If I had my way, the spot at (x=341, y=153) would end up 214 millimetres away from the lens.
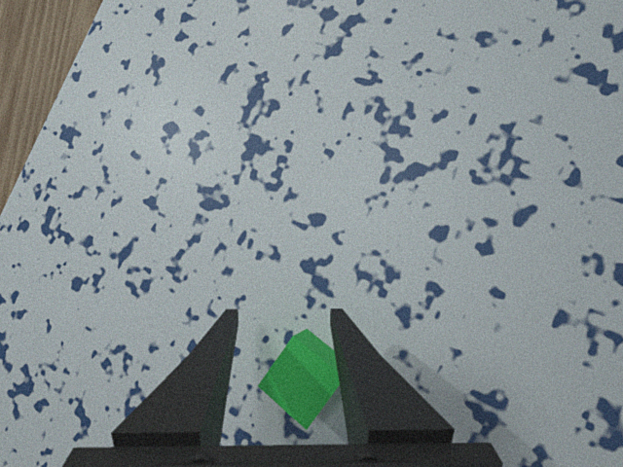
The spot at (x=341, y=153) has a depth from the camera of 183 millimetres.
